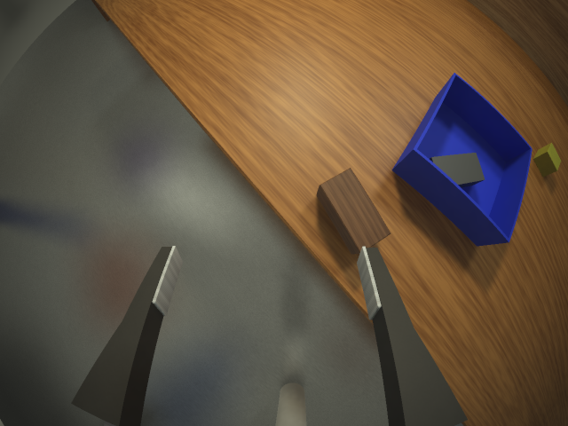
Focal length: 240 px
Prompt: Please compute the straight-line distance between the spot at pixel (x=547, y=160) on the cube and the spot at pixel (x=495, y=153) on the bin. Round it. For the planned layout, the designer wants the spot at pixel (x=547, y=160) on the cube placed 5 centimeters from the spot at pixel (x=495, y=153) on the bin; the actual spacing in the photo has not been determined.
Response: roughly 11 centimeters

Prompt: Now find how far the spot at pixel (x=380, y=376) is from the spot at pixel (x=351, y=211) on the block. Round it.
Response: roughly 86 centimeters

